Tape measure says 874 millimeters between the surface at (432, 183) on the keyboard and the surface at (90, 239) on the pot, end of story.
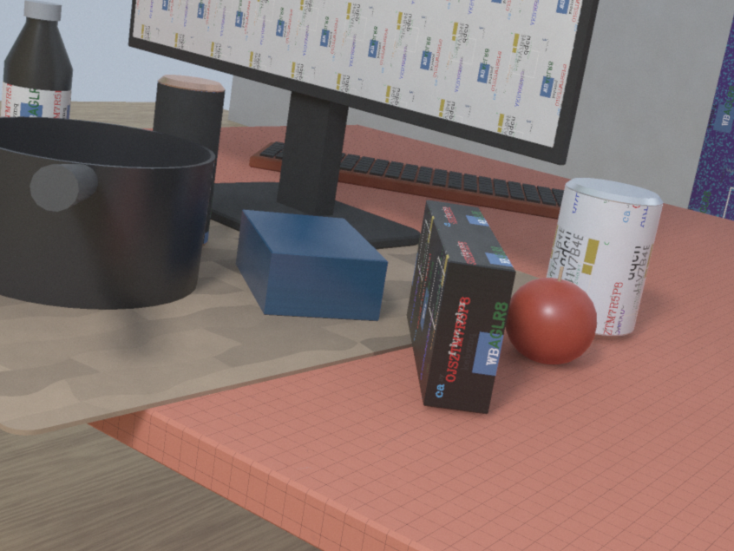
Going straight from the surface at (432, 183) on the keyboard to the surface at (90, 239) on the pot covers 874 millimeters.
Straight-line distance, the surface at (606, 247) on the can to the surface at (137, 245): 455 millimeters.
